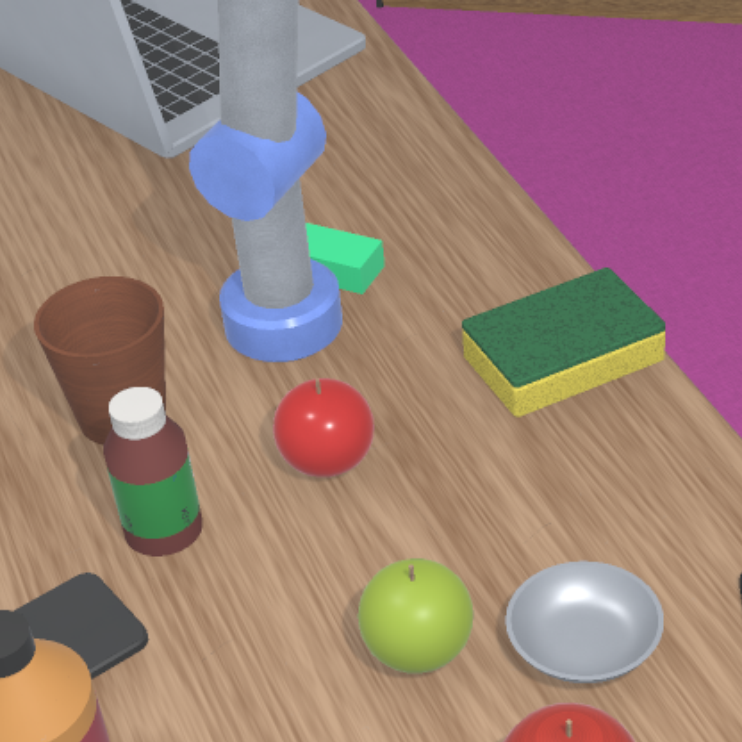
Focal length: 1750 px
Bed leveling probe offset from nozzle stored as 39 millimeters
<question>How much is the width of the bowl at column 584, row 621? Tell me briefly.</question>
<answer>About 85 millimeters.</answer>
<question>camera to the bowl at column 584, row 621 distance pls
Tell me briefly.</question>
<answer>Somewhere near 972 millimeters.</answer>
